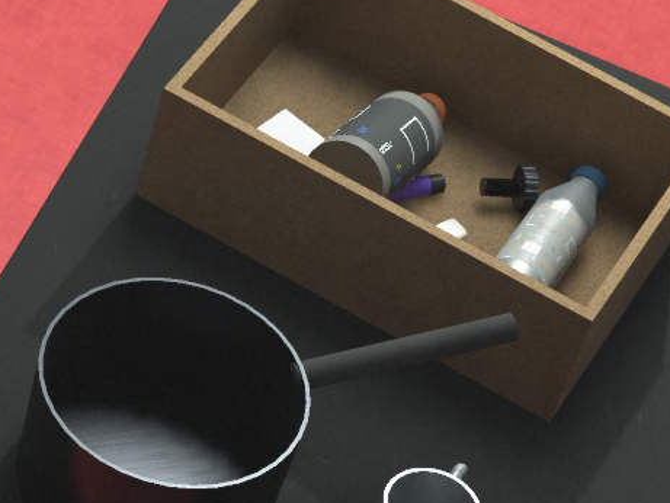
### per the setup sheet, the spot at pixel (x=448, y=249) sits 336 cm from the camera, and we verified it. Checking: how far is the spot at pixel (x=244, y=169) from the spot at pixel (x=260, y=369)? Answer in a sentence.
I get 24 cm.

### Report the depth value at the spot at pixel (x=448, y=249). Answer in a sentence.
That's 336 cm.

